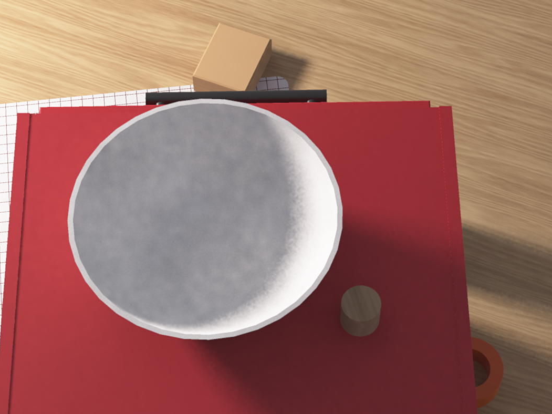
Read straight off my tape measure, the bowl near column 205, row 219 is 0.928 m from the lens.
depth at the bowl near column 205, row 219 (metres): 0.928
